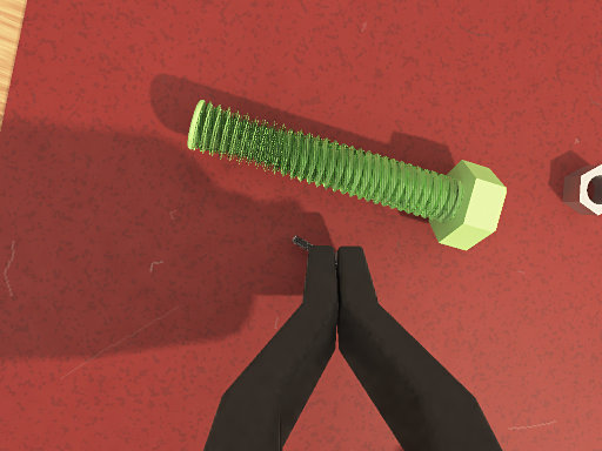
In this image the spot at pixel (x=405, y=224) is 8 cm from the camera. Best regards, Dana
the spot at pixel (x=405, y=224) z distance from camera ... 8 cm
